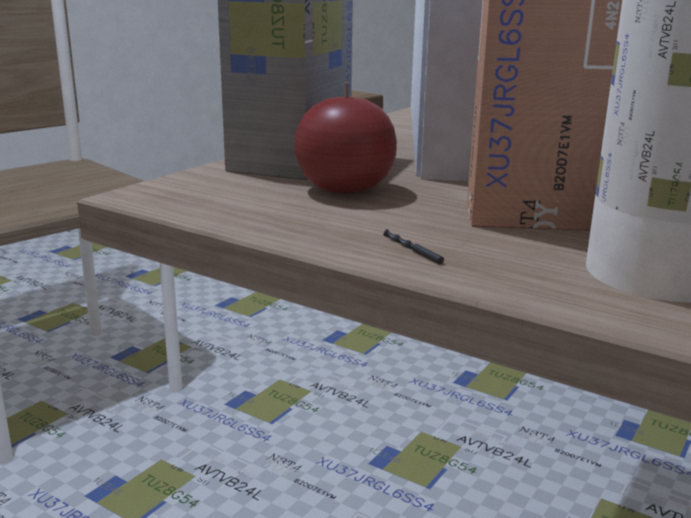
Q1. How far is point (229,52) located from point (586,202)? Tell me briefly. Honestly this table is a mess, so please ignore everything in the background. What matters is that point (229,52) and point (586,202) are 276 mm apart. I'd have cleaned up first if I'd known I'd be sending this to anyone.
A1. 276 mm

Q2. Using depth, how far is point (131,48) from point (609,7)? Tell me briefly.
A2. Straight line: 2730 mm.

